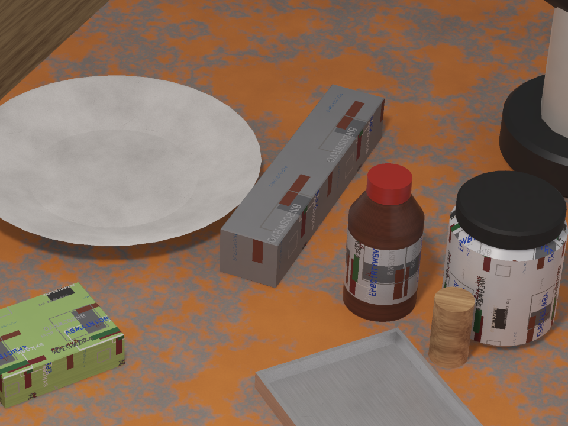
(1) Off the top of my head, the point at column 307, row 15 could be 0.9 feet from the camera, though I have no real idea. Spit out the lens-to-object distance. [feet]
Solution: Approximately 5.5 feet
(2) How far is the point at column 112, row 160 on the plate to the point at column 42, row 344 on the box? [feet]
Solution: Approximately 0.8 feet
